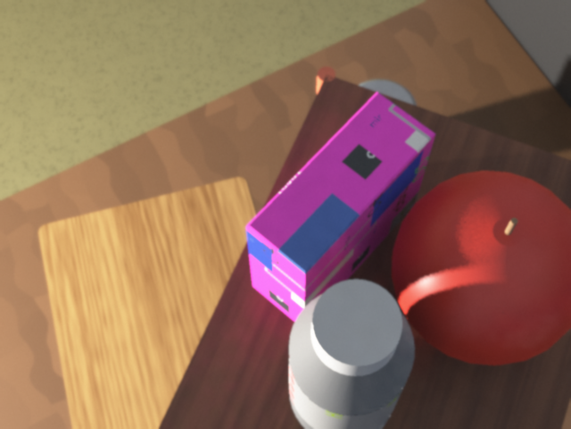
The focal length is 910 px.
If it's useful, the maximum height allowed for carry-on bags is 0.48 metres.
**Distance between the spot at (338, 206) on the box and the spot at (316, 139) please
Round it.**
About 0.1 metres.

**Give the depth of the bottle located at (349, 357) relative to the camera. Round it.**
About 0.3 metres.

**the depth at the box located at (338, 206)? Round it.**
About 0.35 metres.

